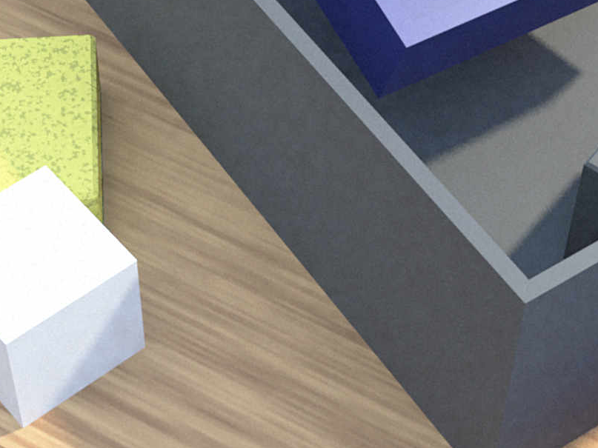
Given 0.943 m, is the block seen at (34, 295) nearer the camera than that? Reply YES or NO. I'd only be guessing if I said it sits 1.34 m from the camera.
YES
